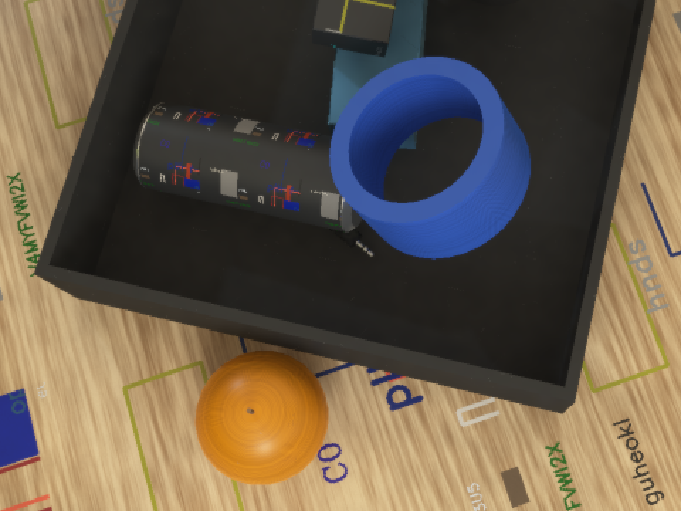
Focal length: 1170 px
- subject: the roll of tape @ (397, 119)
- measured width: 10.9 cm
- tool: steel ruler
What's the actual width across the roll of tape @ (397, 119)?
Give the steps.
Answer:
Physical span = 10.9 cm, as given
So the width is 10.9 cm.
